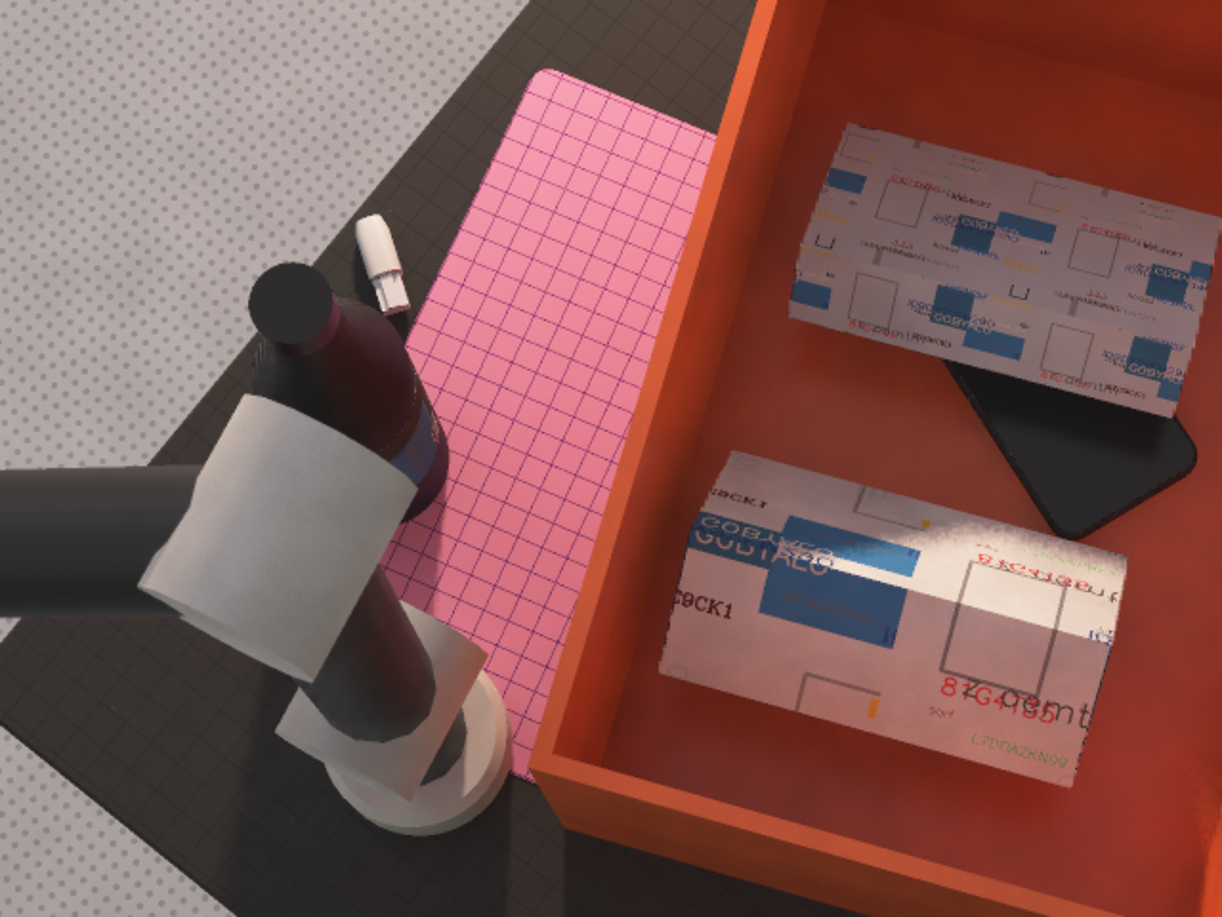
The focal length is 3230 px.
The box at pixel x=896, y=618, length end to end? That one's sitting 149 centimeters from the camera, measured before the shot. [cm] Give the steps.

Depth = 149.0 cm (as stated)
Edge pixels: (684, 559), (1104, 673)
Apparent size = √((1104 − 684)² + (673 − 559)²) = 435 px
Real size = depth × apparent size ÷ focal length = 149.0 × 435 ÷ 3230 = 20.1 cm
